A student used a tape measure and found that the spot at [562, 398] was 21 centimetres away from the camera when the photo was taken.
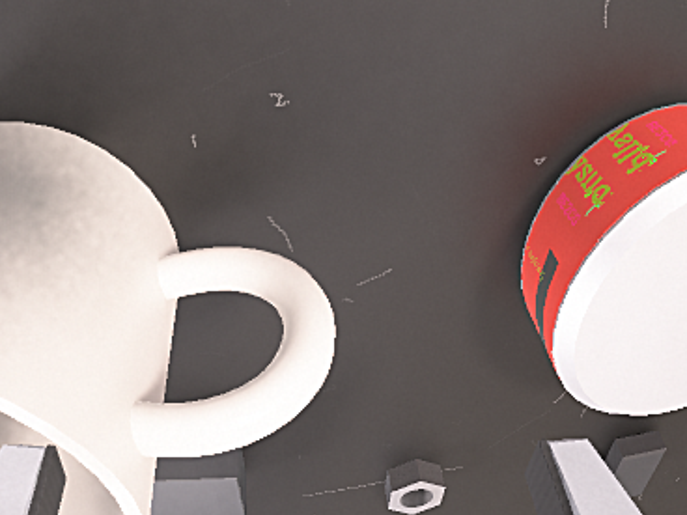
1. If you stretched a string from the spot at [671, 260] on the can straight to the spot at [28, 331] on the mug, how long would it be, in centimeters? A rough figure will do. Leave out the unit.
13
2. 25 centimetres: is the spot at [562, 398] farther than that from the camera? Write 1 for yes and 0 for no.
0
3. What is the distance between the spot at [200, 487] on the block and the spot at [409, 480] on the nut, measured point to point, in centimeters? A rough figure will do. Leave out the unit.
7
